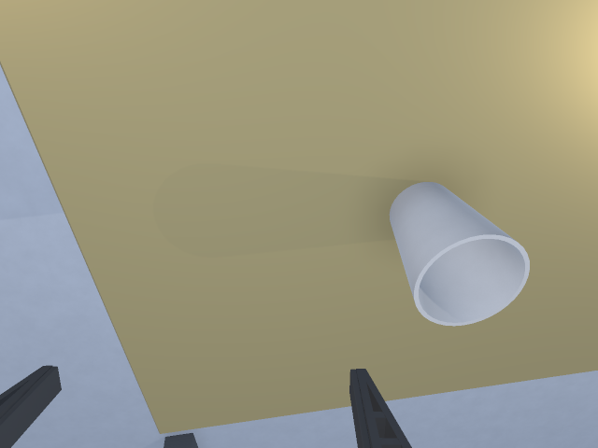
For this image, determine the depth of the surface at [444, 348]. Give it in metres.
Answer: 0.444 m
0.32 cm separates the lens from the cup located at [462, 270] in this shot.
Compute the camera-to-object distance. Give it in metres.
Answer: 0.32 cm can't be right. It looks like about 0.319 m.
